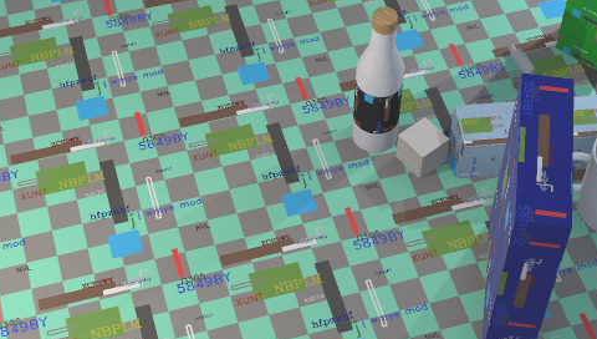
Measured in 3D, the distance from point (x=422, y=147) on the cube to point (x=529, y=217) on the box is 0.37 meters.
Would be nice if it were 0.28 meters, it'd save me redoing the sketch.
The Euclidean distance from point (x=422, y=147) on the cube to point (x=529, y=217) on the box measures 0.37 meters.
